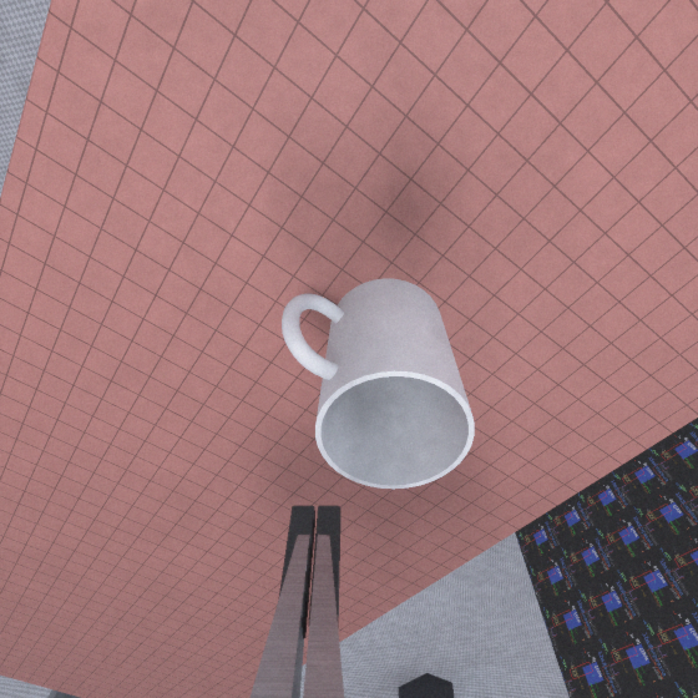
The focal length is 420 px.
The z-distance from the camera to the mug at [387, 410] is 29.8 cm.
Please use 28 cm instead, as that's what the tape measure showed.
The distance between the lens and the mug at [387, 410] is 28 cm.
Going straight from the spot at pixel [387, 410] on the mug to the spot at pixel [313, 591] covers 18.1 cm.
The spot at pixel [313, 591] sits 10.3 cm from the camera.
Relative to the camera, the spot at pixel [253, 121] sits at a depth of 23.1 cm.
